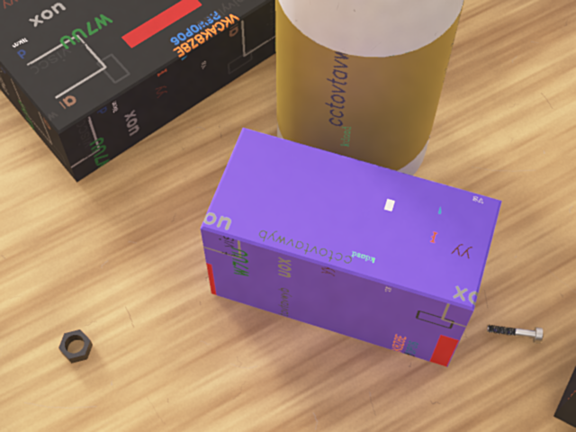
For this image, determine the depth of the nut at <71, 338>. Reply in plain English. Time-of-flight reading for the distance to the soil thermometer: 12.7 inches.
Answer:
Roughly 12.8 inches.
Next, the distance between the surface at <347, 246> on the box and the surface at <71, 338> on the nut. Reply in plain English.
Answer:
About 4.2 inches.
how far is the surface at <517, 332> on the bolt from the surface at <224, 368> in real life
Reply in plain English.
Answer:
Somewhere around 4 inches.
